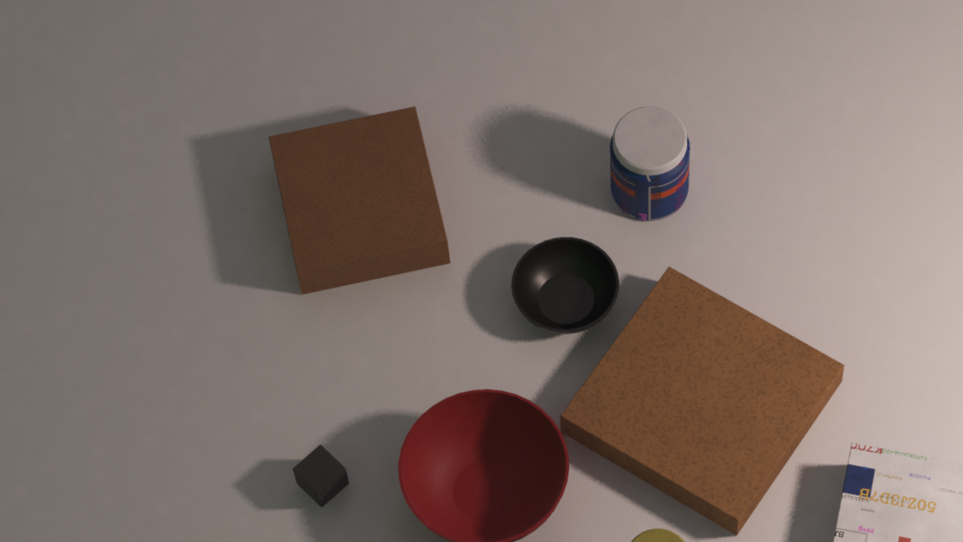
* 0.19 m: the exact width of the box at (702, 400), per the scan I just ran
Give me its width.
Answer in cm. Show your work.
Actual size = 19.0 cm (given)
So the width is 19.0 cm.
